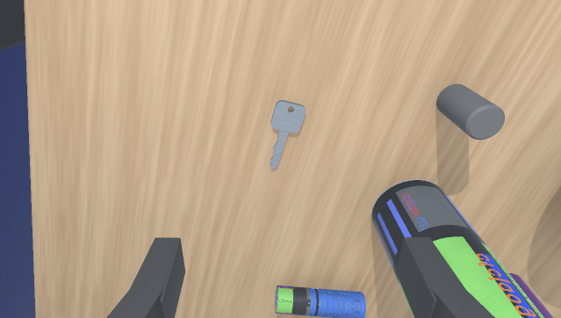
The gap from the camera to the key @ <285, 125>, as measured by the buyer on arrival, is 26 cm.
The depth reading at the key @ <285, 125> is 26 cm.
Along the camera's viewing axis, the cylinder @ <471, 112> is 22.2 cm out.
